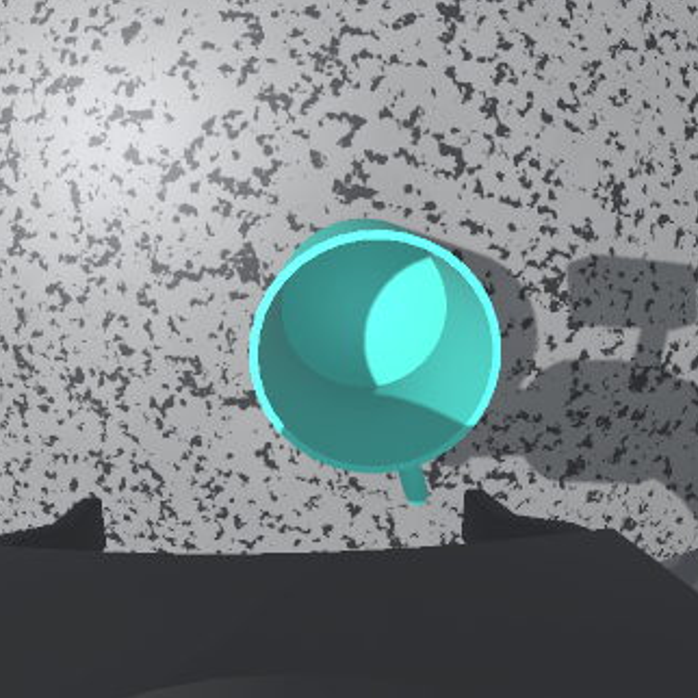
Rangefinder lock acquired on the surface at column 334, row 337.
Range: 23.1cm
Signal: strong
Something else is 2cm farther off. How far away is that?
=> 25.1cm
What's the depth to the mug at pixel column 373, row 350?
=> 23.3cm
